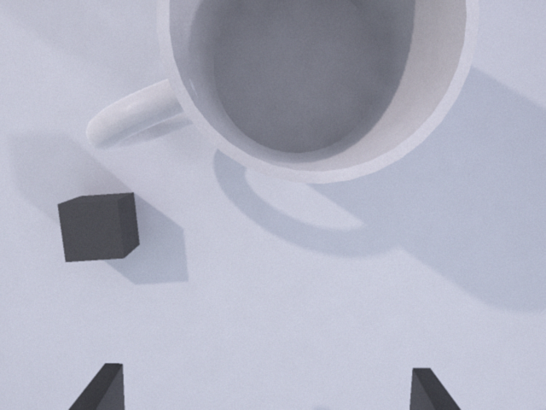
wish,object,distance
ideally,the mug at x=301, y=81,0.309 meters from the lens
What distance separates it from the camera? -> I'd estimate 0.206 meters.
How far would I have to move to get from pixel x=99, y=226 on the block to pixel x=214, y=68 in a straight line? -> It's about 0.08 meters.
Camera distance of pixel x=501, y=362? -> Close to 0.23 meters.
